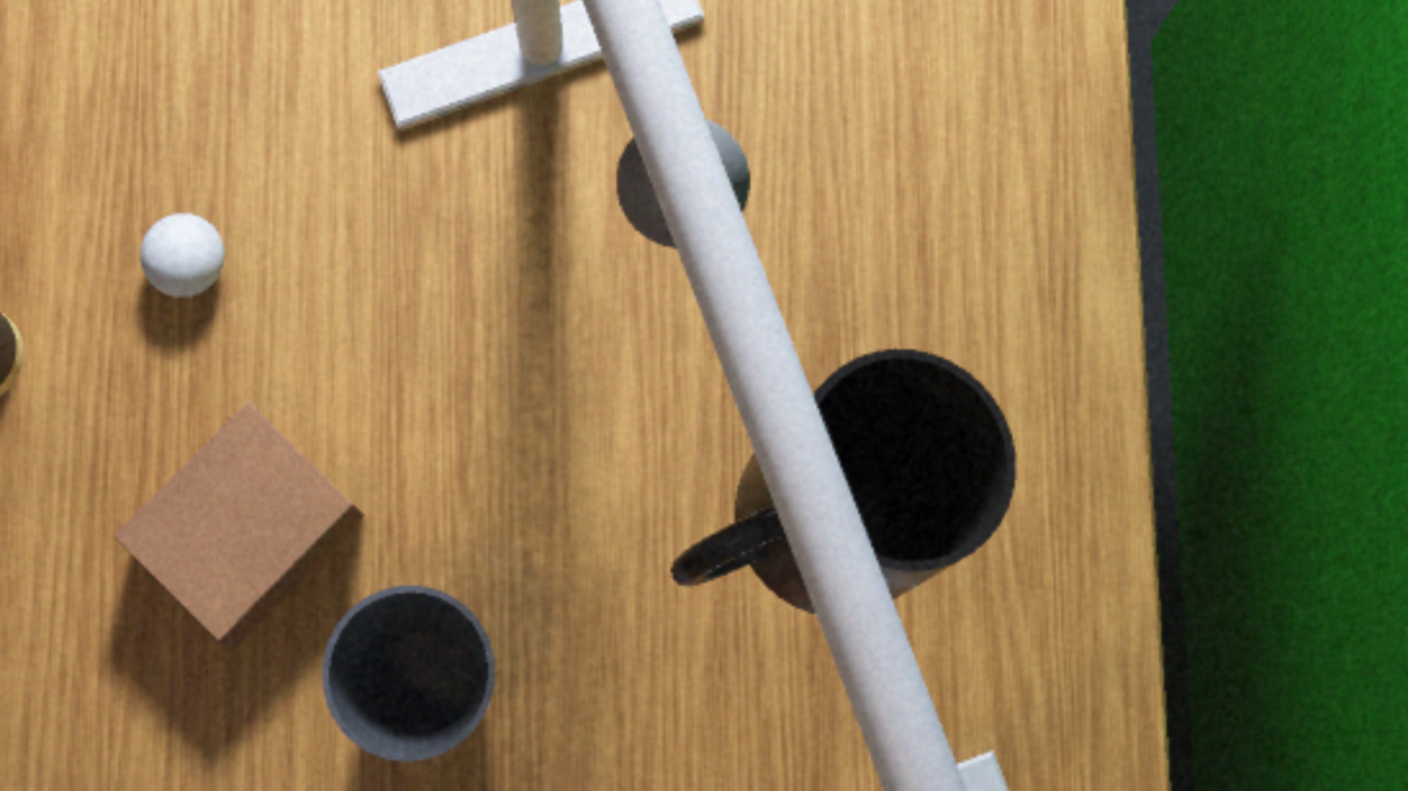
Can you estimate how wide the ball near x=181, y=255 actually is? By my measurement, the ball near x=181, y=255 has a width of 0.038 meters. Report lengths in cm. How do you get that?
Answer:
Real span = 3.8 cm (your figure)
No estimate is needed, so the answer is 3.8 cm.
